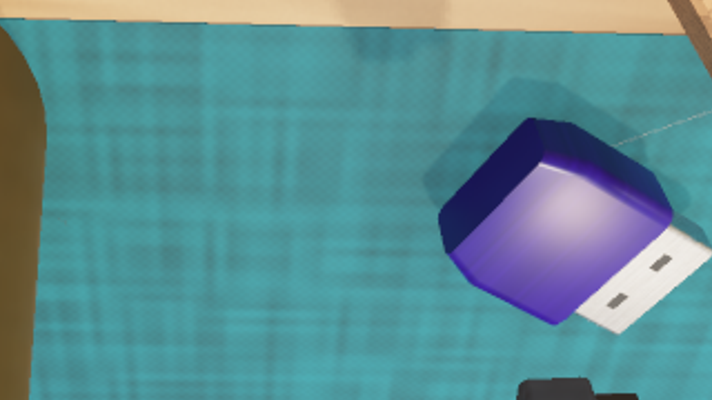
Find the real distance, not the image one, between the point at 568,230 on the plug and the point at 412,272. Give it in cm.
Approx. 2.9 centimeters.

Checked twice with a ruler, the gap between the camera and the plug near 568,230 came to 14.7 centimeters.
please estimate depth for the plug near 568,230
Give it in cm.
14.7 centimeters.

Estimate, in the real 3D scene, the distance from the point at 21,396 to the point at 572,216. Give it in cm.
Approx. 7.9 centimeters.

